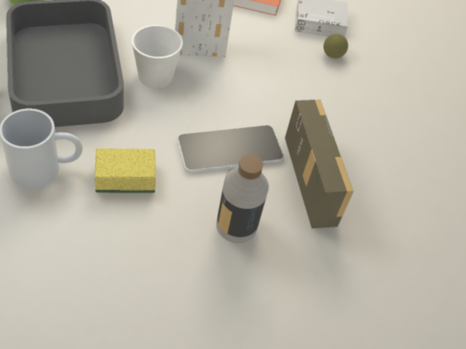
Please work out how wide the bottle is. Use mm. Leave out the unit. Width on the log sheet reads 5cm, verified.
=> 50
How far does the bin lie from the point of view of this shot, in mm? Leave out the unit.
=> 984
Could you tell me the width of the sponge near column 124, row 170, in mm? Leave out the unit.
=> 76
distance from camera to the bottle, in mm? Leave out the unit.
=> 735
